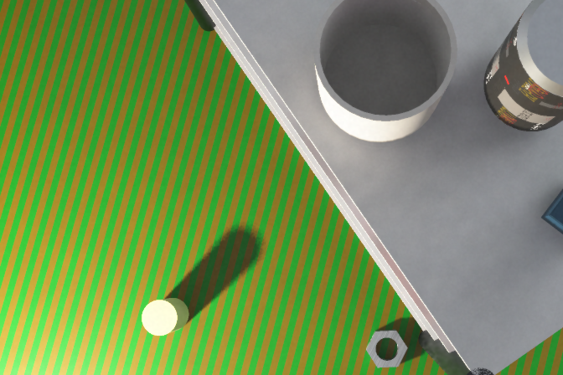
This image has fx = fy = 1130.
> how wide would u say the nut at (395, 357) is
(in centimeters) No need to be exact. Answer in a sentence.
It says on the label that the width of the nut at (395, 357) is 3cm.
The physical width of the nut at (395, 357) comes out to 3cm.
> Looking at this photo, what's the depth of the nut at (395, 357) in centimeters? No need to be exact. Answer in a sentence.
Measured from the camera, the nut at (395, 357) is 84cm away.
